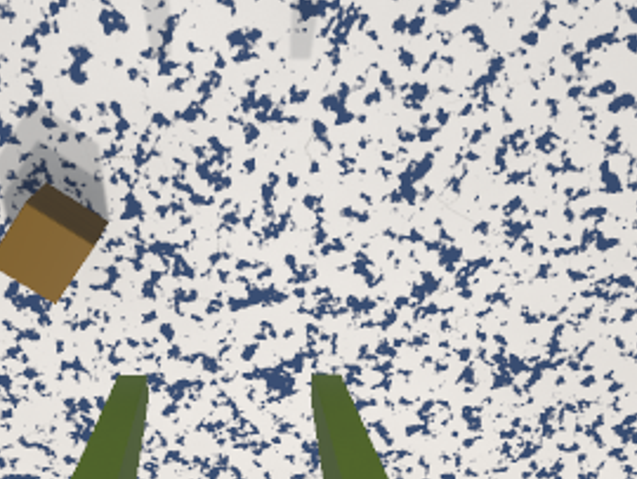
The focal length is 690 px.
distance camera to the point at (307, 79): 0.217 metres
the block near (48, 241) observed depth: 0.201 metres
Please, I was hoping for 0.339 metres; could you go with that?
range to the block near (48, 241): 0.201 metres
